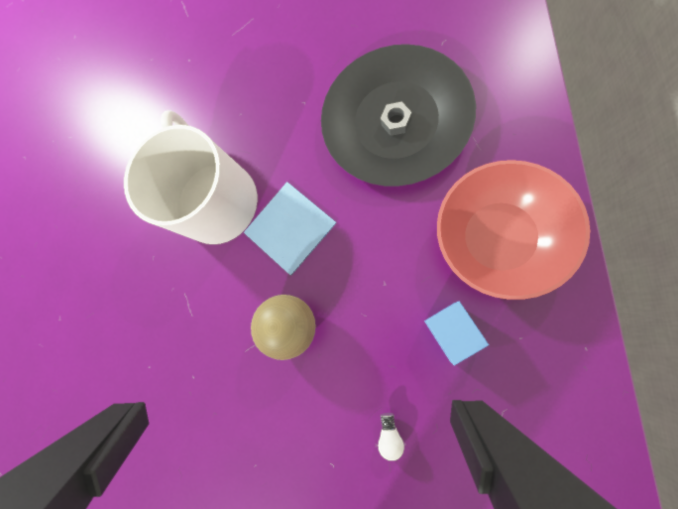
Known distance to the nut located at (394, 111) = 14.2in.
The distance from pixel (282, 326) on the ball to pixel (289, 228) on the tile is 4.4in.
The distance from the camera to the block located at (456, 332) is 11.6in.
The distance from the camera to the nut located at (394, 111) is 14.2in.
